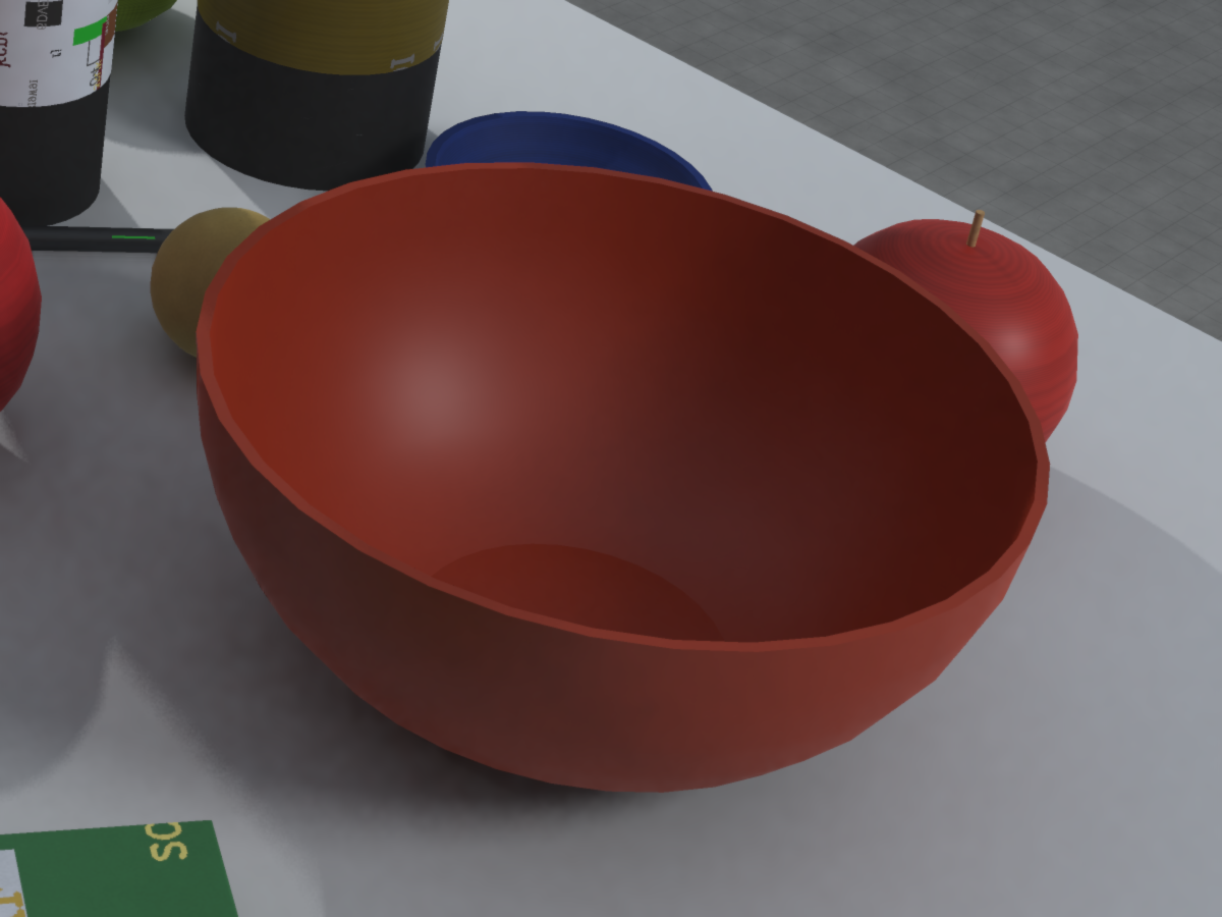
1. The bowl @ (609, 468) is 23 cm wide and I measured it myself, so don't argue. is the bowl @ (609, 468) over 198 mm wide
yes
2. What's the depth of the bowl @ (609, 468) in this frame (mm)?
930
